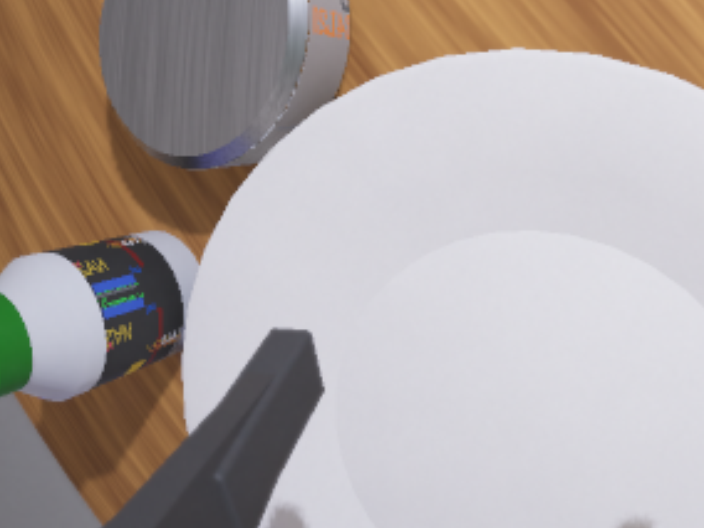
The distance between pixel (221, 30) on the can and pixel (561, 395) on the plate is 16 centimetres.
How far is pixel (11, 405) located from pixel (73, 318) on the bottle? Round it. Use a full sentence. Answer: The vector from pixel (73, 318) on the bottle to pixel (11, 405) has a length of 195 centimetres.
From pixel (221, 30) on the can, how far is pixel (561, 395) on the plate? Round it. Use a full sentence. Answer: The Euclidean distance from pixel (221, 30) on the can to pixel (561, 395) on the plate measures 16 centimetres.
